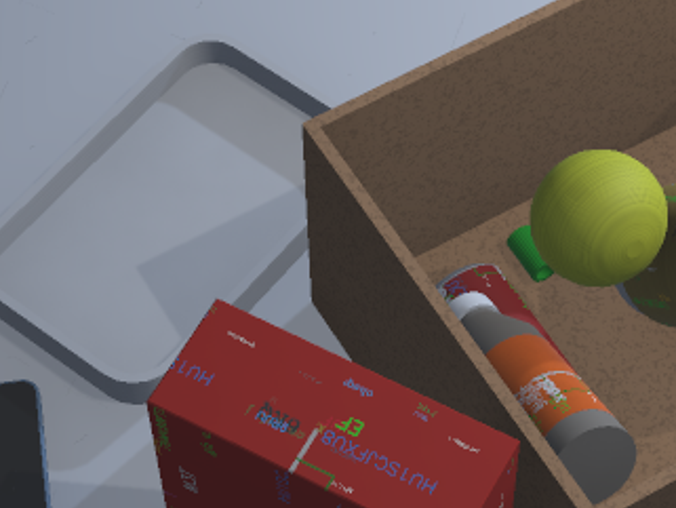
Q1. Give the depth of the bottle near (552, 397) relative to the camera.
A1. ~108.3cm

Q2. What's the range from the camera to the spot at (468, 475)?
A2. ~98cm

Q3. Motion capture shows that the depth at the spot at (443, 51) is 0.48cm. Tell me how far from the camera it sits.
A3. Roughly 136.4cm. The 0.48cm figure must have the wrong number or unit.

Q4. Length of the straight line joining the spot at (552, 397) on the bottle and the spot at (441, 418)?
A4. ~10.5cm

